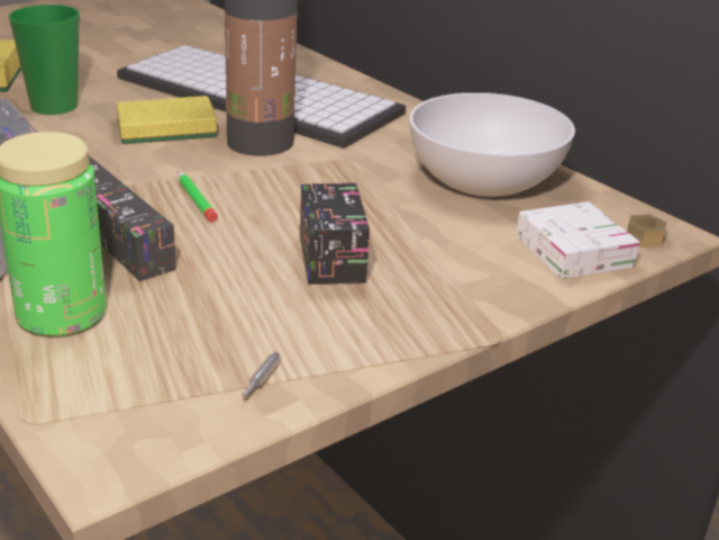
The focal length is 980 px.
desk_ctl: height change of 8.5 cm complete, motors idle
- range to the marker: 96 cm
